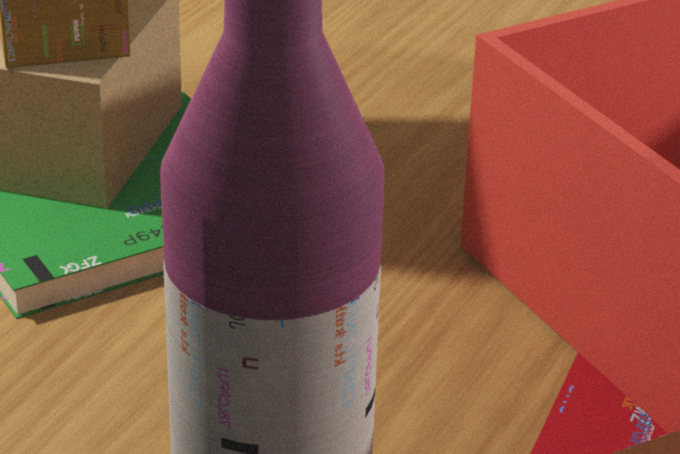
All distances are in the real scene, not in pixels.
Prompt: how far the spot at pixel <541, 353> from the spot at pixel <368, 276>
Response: 9.5 inches.

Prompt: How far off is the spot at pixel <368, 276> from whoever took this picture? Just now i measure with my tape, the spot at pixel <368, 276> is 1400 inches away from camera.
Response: About 22.9 inches, going by the photo. Is 1400 inches a typo?

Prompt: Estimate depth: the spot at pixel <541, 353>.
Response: 31.6 inches.

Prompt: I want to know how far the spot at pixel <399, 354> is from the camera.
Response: 31.5 inches.

